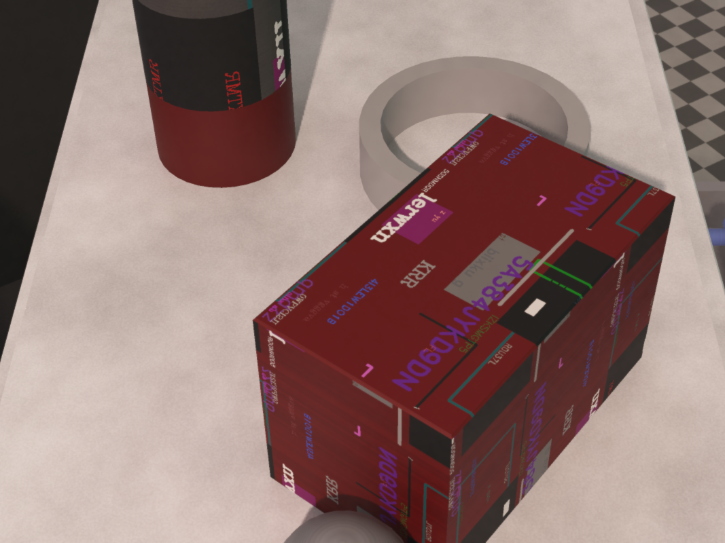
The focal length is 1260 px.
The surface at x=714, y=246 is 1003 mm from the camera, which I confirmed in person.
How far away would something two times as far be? 2006 mm
